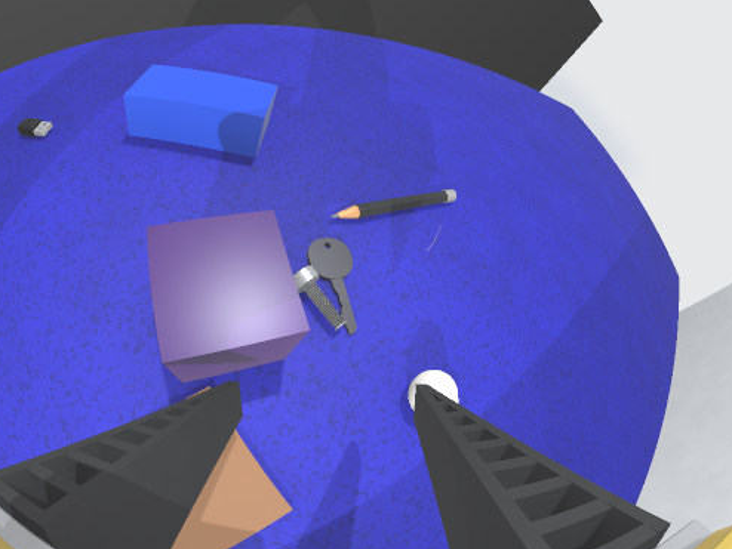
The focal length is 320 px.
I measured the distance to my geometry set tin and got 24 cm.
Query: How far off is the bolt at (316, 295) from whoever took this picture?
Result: ~16.4 cm
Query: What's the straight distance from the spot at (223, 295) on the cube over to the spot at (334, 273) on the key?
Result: ~8.6 cm
